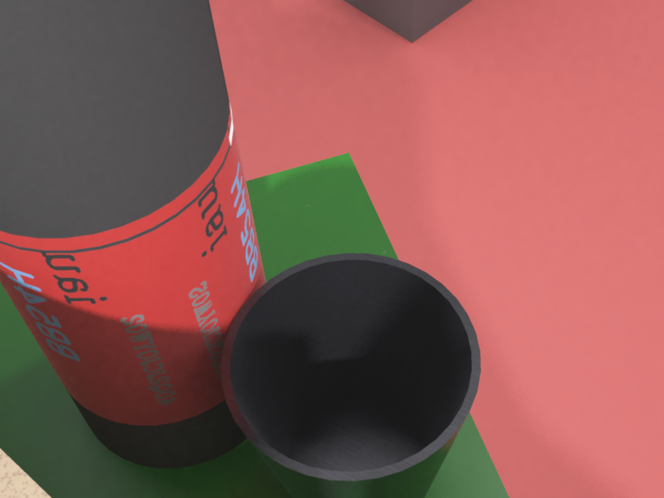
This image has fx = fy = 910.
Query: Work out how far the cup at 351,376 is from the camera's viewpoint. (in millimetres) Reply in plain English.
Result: The z-distance from the camera to the cup at 351,376 is 373 millimetres.
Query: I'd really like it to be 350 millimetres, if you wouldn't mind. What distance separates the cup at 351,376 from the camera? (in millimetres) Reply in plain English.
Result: The camera is separated from the cup at 351,376 by 373 millimetres.
